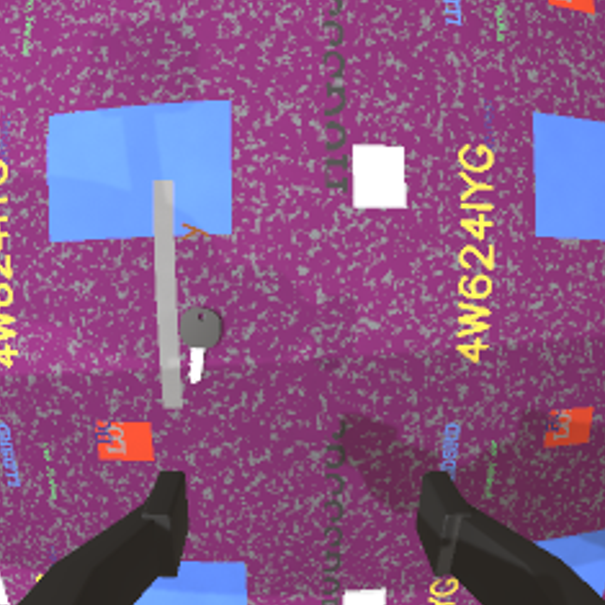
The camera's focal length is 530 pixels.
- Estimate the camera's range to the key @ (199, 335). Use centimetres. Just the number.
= 26.9
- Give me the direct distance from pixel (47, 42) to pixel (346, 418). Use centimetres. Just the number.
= 26.9
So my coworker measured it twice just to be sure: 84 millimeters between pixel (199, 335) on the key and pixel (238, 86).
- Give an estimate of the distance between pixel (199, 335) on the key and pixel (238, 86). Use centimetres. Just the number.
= 8.4
